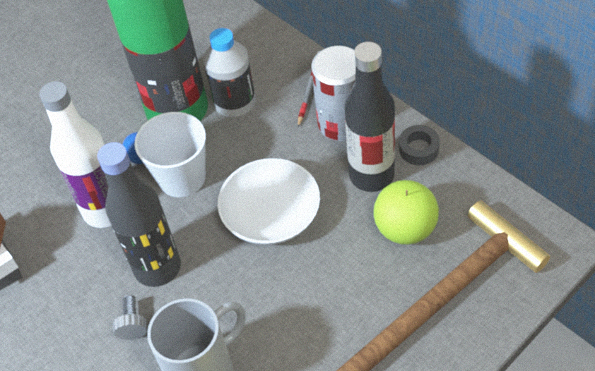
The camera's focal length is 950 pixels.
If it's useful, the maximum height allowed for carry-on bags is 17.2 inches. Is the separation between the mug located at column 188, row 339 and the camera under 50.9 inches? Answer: Yes.
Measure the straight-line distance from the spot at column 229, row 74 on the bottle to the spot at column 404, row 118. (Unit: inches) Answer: Around 9.6 inches.
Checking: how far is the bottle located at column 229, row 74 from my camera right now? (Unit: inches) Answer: Around 49 inches.
